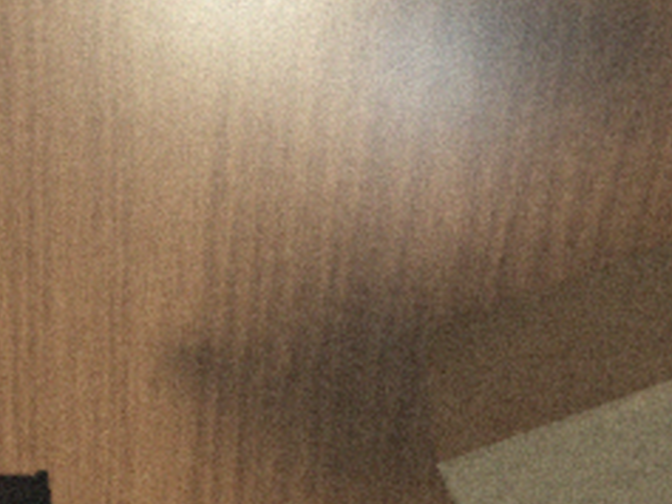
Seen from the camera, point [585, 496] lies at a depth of 12 cm.
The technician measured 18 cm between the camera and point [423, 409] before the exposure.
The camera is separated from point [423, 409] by 18 cm.
